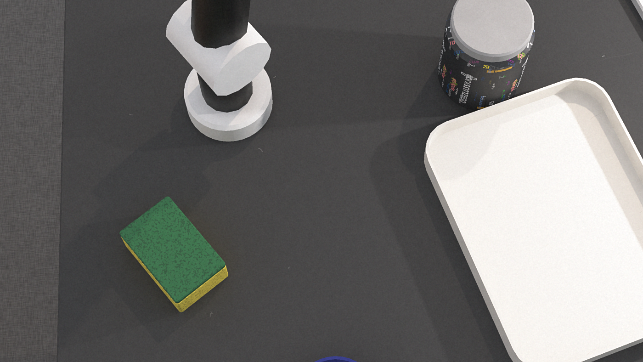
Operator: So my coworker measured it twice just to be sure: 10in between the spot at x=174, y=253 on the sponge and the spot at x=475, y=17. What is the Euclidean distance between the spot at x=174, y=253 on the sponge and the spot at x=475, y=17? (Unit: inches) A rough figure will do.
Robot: 10in
